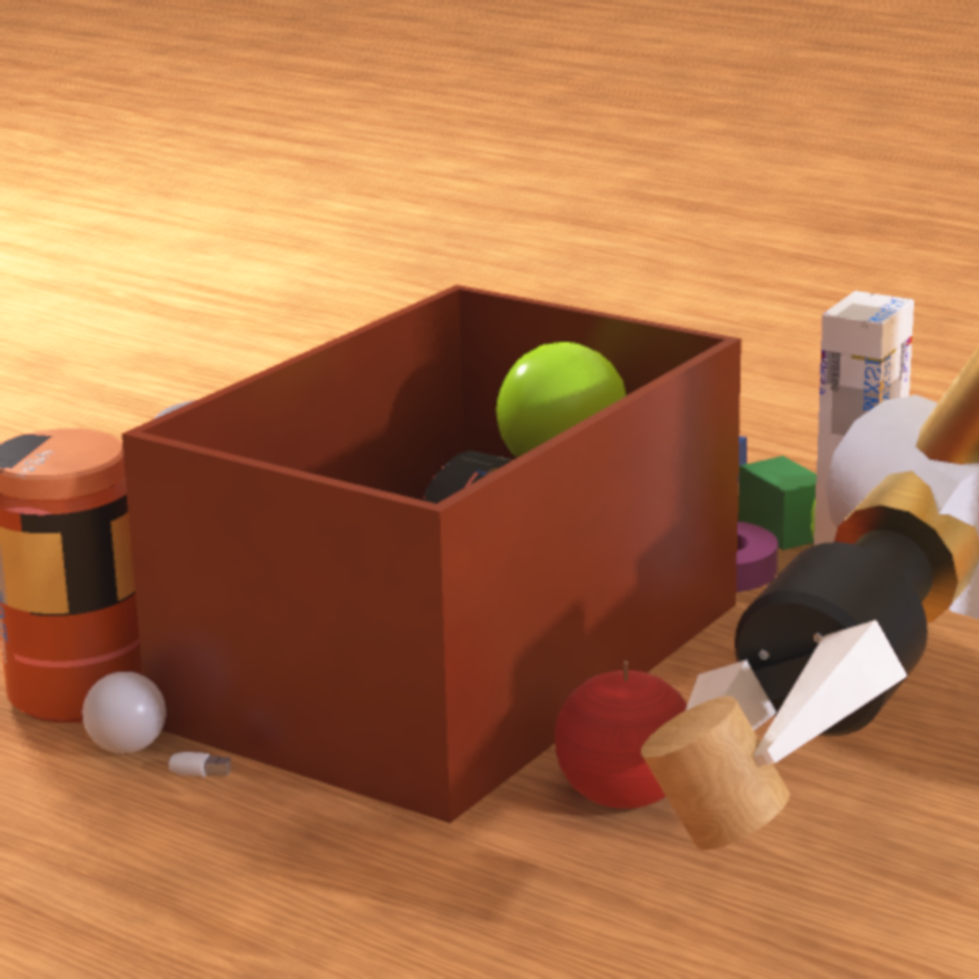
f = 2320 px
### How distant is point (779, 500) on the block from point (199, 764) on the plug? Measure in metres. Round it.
roughly 0.4 m

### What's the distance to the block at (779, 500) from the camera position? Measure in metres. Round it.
roughly 1.5 m

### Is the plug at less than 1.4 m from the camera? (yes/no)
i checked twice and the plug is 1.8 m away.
no

